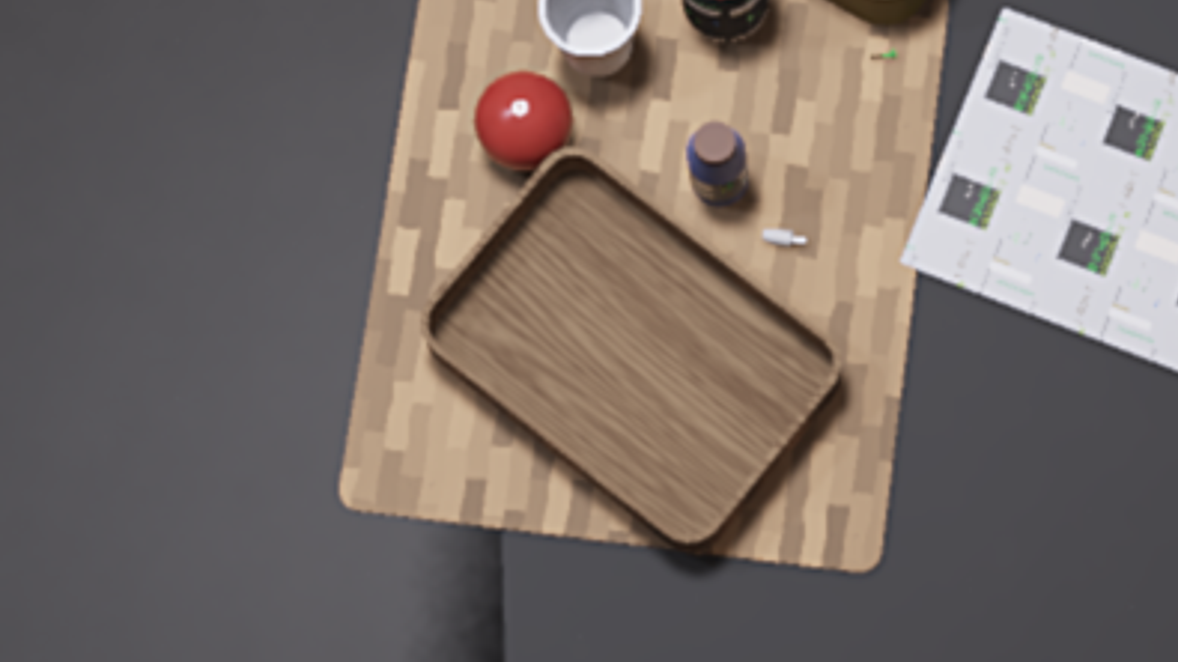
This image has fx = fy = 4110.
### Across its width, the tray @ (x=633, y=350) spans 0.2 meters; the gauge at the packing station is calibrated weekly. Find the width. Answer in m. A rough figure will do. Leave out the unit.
0.2

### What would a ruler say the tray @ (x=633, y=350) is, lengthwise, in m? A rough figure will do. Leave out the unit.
0.3

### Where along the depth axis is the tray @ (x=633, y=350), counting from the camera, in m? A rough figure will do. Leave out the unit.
3.2

